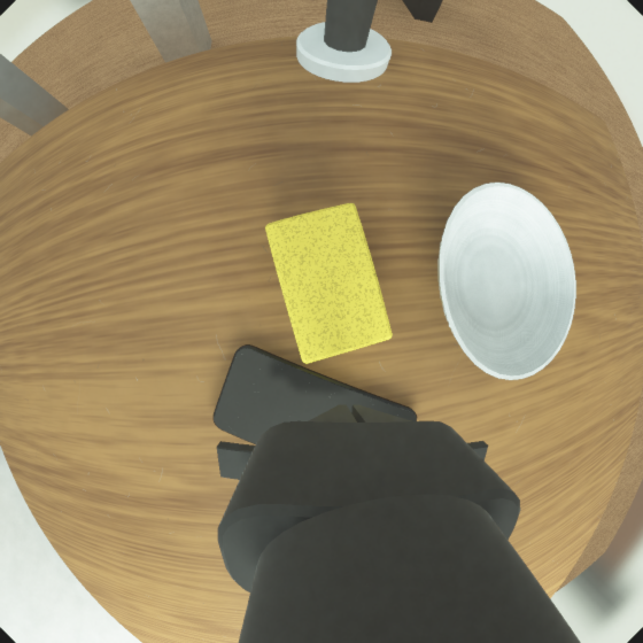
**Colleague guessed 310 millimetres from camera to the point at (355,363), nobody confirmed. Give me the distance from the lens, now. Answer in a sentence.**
Along the camera's viewing axis, the point at (355,363) is 197 millimetres out.

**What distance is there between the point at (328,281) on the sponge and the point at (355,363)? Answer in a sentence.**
From the point at (328,281) on the sponge to the point at (355,363) it is 67 millimetres.

